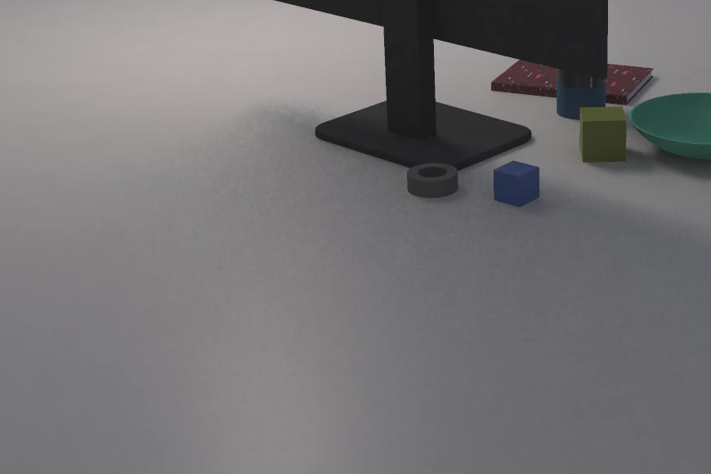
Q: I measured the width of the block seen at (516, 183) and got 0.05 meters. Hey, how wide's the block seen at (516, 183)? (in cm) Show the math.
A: Physical span = 5.0 cm (as stated)
So the width is 5.0 cm.
